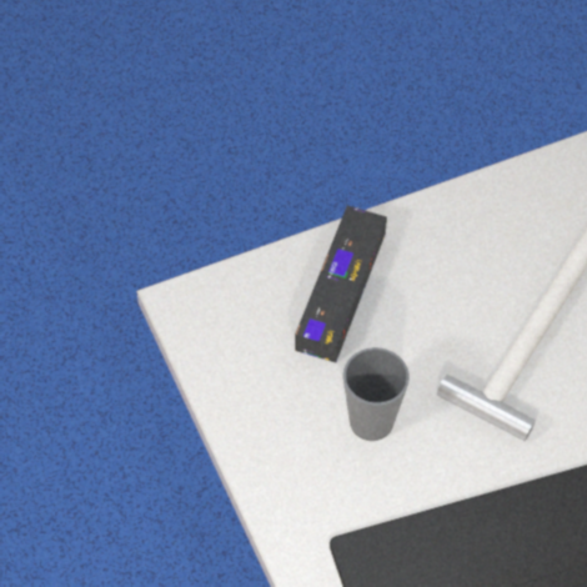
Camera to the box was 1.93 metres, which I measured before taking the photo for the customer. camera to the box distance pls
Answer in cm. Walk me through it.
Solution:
Distance from the camera = 193.0 cm (as stated)
So the depth is 193.0 cm.
